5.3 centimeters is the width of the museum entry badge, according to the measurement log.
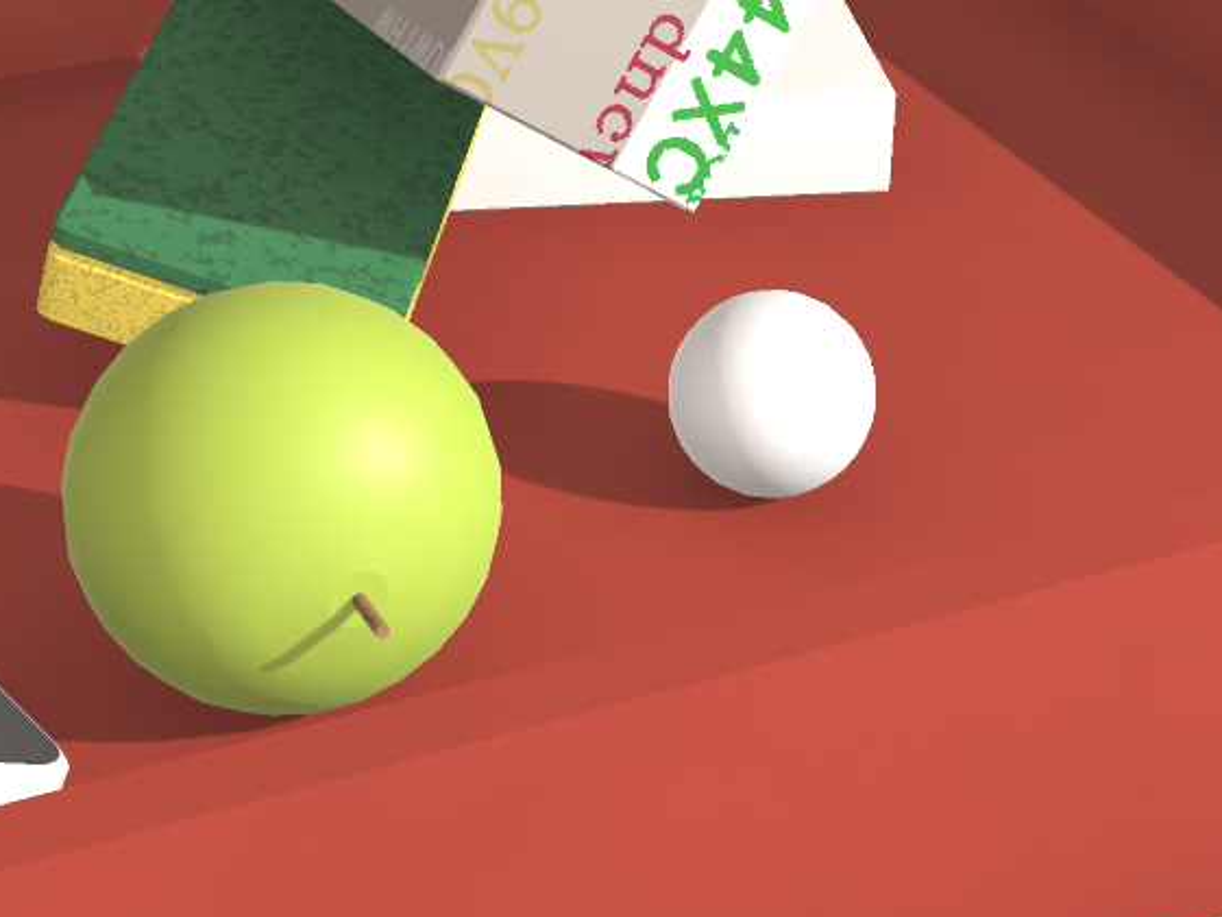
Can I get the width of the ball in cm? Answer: 3.9
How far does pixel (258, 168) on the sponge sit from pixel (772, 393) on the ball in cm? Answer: 11.8
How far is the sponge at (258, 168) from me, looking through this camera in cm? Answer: 59.7
